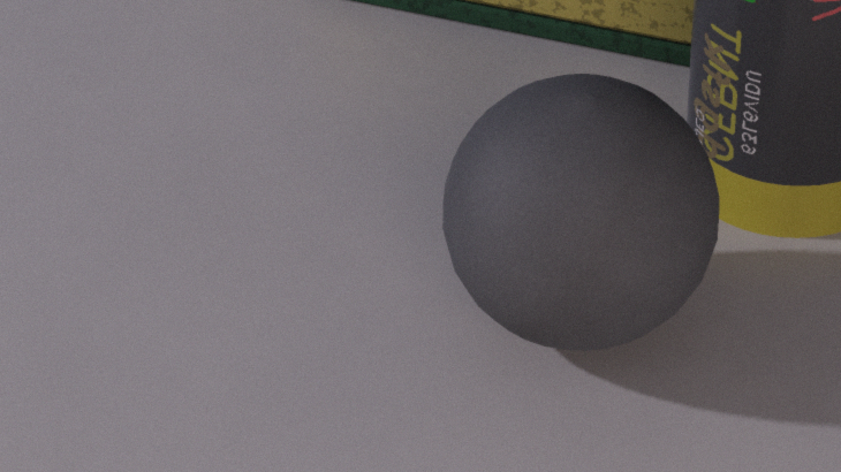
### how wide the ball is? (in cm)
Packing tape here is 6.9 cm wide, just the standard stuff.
~6cm

